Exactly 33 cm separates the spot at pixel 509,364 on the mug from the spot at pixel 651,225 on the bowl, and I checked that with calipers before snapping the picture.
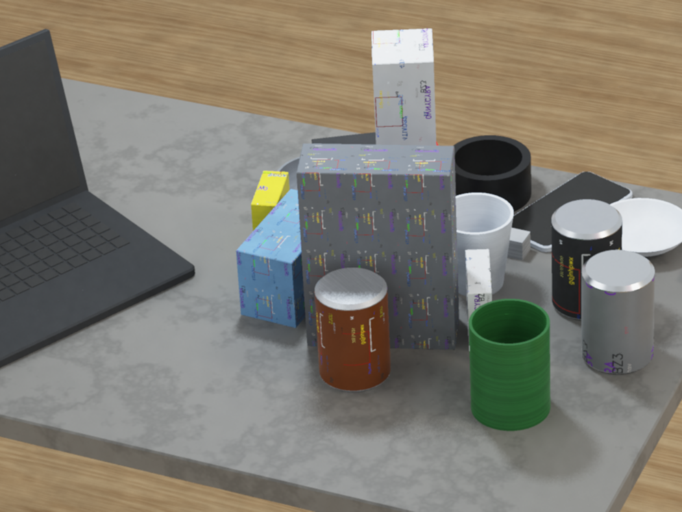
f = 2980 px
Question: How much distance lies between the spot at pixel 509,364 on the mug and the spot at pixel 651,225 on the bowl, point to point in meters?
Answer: 0.33m

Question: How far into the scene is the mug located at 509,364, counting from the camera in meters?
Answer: About 2.41m

